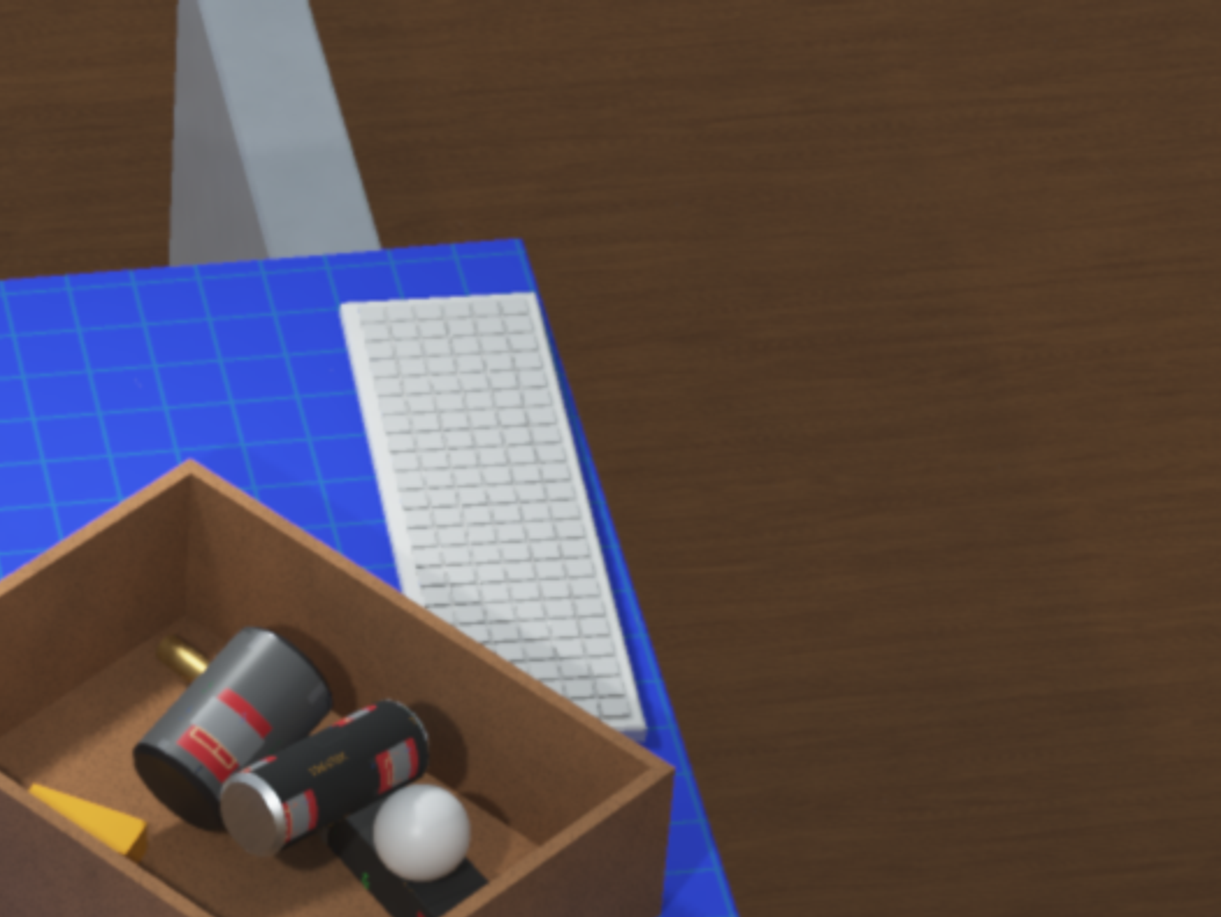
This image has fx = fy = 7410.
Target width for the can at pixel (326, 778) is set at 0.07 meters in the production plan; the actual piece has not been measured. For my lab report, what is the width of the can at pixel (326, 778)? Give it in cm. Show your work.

Distance from the camera ≈ 437.7 cm
Edge pixels: (304, 738), (345, 816)
Size in the image = √((345 − 304)² + (816 − 738)²) = 88 px
Real size = distance from the camera × size in the image / focal length = 437.7 × 88 / 7410 = 5.2 cm
